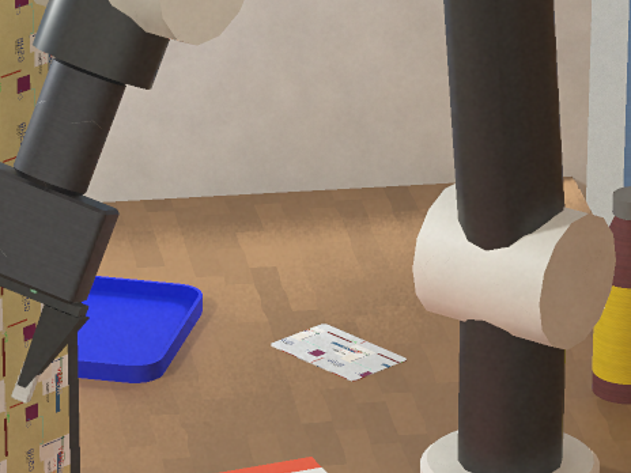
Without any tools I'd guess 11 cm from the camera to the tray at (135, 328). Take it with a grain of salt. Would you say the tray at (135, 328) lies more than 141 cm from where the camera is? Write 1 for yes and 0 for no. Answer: 1
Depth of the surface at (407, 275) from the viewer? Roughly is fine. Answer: ~341 cm
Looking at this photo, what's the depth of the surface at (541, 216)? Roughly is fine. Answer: ~294 cm
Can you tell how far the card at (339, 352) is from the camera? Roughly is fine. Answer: ~328 cm
